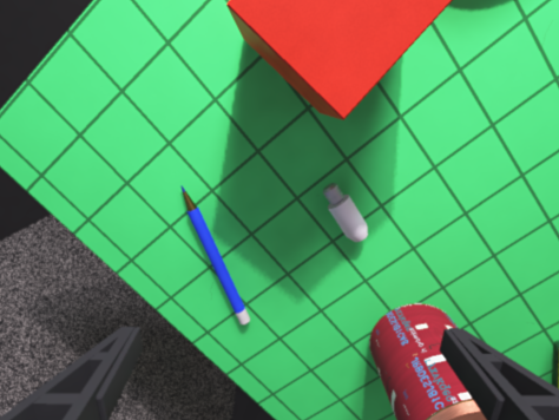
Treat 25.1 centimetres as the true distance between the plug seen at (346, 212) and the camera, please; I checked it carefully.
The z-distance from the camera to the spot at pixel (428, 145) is 25.6 centimetres.
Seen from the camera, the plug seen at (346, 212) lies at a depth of 25.1 centimetres.
